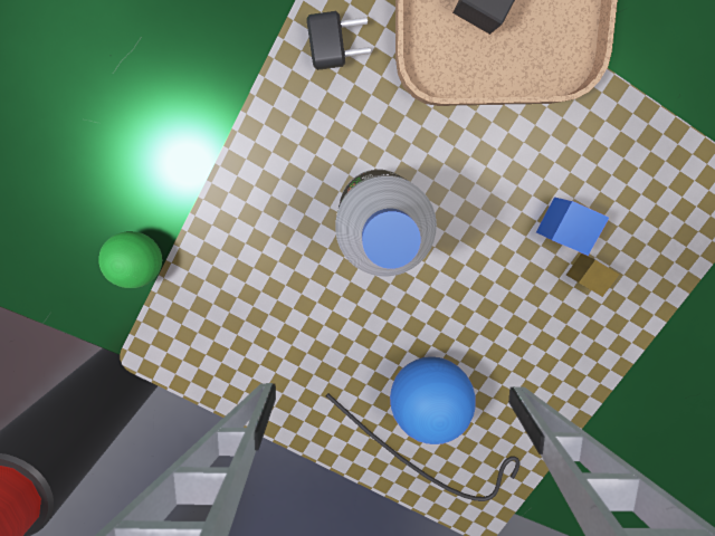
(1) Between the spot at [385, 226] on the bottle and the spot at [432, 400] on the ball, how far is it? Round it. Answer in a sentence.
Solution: That's roughly 16 cm.
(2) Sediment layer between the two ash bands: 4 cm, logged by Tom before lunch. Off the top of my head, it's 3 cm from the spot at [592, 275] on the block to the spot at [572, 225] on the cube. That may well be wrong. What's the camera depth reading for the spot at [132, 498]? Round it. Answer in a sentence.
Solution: The camera is 133 cm from the spot at [132, 498].
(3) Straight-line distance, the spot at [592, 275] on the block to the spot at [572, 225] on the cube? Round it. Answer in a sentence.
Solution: I get 5 cm.
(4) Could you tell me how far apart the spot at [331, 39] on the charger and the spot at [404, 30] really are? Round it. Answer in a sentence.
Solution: They're about 5 cm apart.
